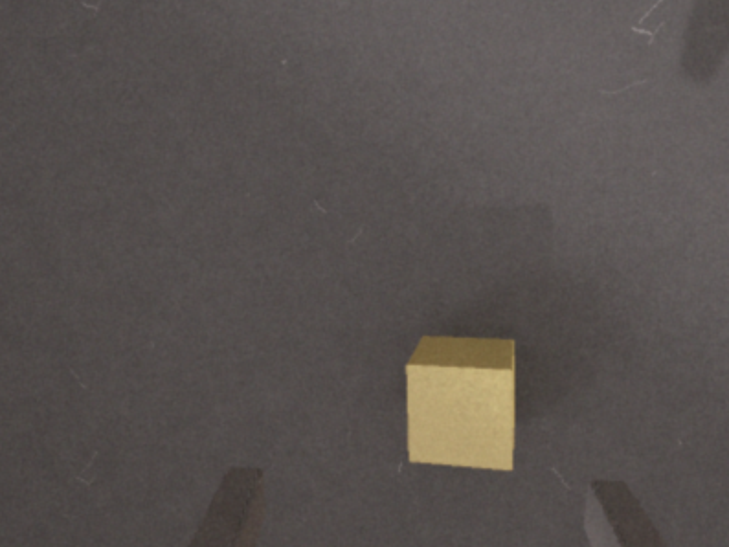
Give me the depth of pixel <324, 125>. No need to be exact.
0.25 meters
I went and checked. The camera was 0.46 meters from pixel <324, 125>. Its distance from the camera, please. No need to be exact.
0.46 meters
